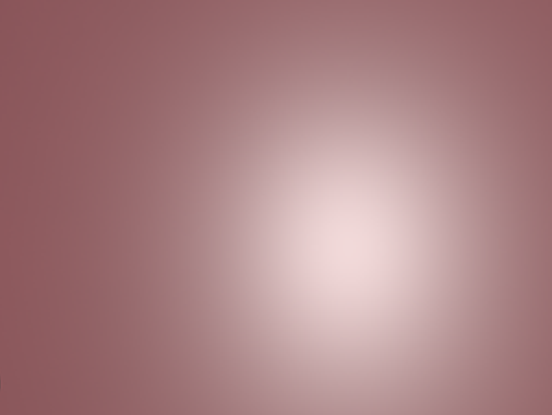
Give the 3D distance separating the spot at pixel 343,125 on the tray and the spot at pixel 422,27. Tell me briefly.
That's roughly 21 mm.
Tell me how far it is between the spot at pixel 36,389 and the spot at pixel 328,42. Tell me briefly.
I get 95 mm.
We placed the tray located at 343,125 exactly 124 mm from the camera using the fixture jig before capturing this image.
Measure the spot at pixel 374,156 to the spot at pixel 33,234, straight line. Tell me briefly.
It comes to 63 mm.
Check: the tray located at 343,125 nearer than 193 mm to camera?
Yes
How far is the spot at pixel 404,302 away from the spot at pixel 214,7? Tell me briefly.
I get 65 mm.
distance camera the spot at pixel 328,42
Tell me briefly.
117 mm.
